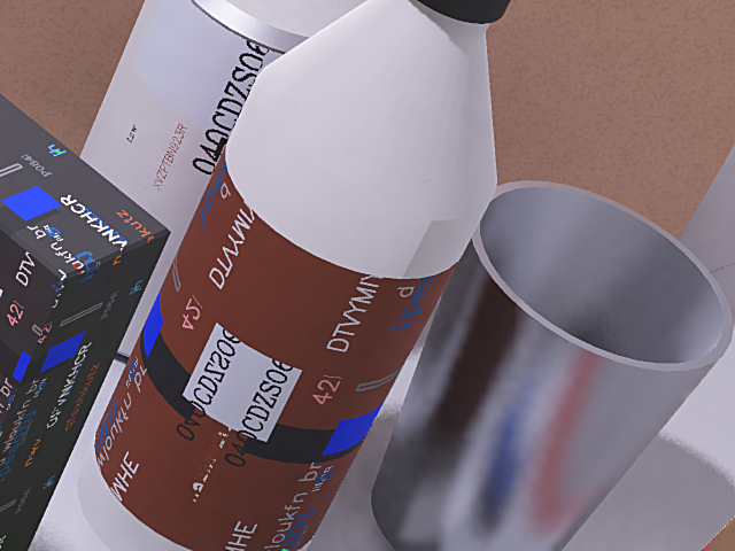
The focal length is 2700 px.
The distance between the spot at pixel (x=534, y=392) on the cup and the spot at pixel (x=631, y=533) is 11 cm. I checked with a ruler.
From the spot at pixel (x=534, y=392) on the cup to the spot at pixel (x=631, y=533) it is 11 cm.
